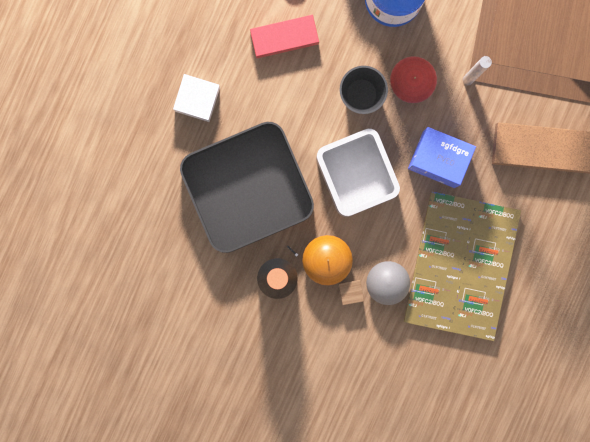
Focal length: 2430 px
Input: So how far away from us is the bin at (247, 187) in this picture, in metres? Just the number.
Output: 3.73
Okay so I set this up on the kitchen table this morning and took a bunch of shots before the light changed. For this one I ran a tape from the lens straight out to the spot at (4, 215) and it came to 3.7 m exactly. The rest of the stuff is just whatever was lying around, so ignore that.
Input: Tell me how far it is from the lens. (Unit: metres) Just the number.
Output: 3.7
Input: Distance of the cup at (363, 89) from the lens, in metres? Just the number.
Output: 3.7
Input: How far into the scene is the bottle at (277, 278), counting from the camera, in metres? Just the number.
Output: 3.47
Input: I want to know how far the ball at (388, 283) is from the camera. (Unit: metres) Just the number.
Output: 3.64
